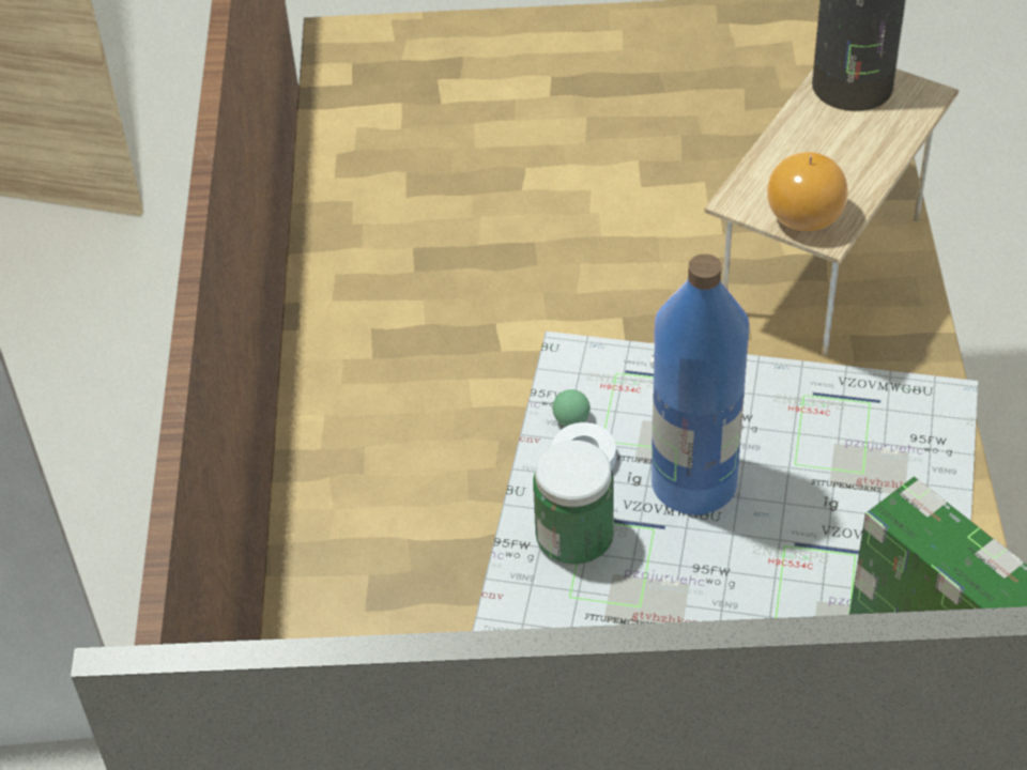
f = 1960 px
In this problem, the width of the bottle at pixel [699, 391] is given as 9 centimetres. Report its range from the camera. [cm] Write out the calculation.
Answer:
True span = 9.0 cm (your figure)
Endpoints: (653, 381), (745, 386)
Span in pixels = √((745 - 653)² + (386 - 381)²) = 92 px
Distance from the camera = focal length · true span / span in pixels = 1960 · 9.0 / 92 = 191.7 cm
